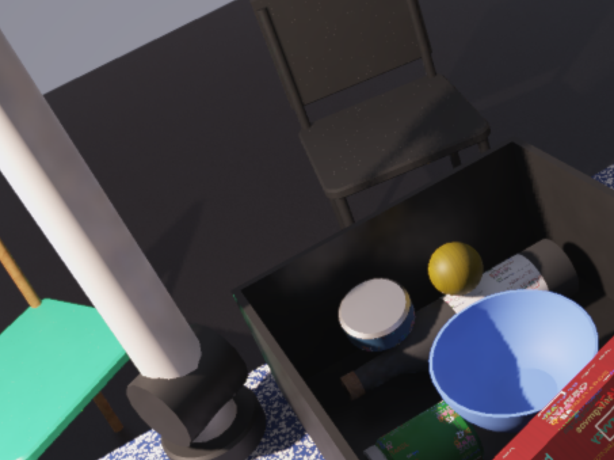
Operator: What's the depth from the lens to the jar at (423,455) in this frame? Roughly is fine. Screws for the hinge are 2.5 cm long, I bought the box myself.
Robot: 89 cm
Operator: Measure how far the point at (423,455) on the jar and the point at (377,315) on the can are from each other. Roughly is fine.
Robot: 19 cm
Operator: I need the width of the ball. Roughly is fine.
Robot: 6 cm
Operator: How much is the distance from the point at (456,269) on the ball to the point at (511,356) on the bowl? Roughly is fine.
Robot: 11 cm
